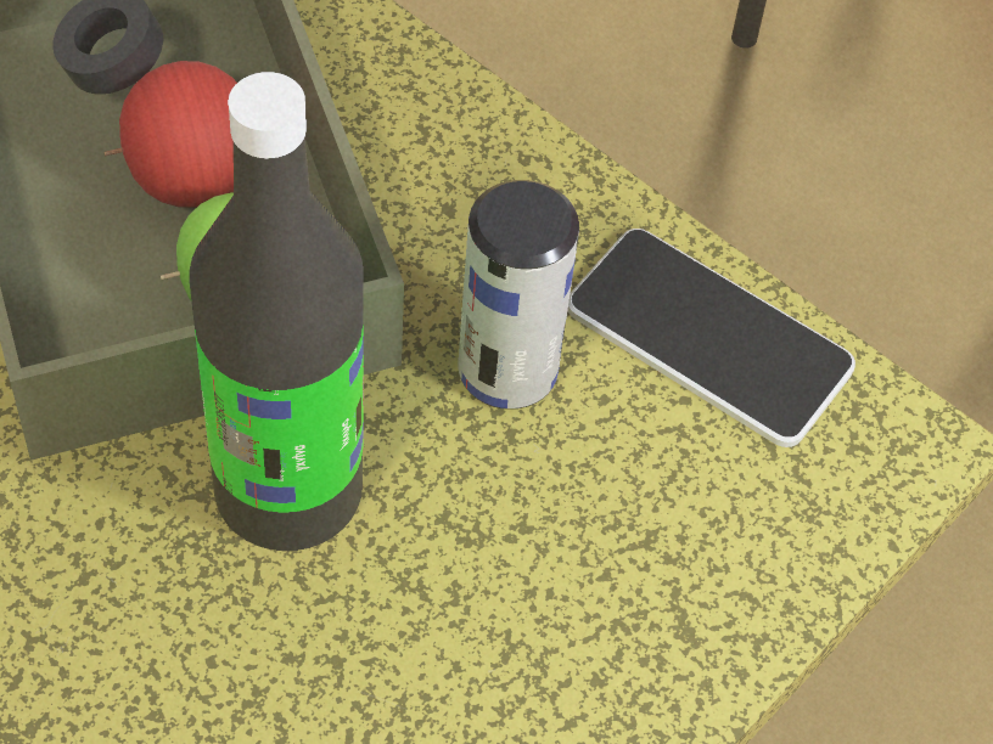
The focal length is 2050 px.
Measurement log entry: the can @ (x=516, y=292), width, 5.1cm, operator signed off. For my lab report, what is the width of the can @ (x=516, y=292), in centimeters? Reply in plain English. Measured across, the can @ (x=516, y=292) comes to 5.1 cm.
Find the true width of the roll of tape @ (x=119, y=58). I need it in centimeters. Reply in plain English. The physical width of the roll of tape @ (x=119, y=58) comes out to 5.6 cm.
